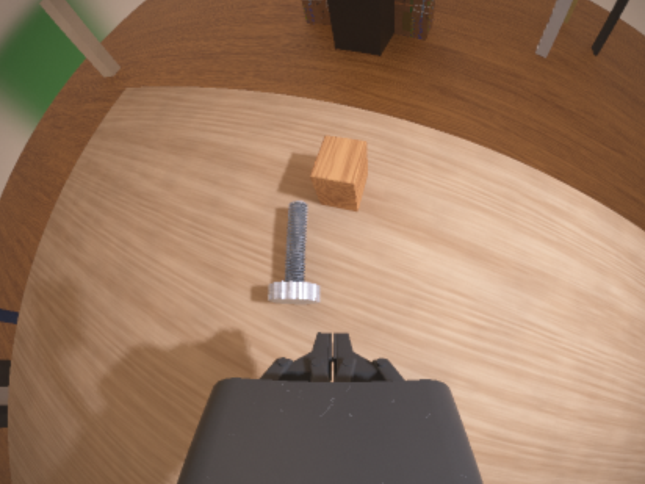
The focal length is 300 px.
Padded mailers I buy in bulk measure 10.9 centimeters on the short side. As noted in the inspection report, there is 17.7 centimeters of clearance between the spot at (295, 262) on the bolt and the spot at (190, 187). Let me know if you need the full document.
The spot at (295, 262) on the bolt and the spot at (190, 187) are 17.7 centimeters apart.
